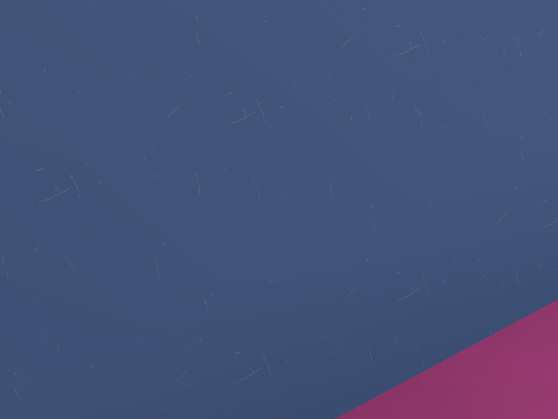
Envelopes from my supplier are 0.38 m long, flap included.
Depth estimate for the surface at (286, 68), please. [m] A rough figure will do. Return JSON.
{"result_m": 0.61}

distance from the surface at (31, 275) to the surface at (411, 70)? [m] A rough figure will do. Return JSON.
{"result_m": 0.11}

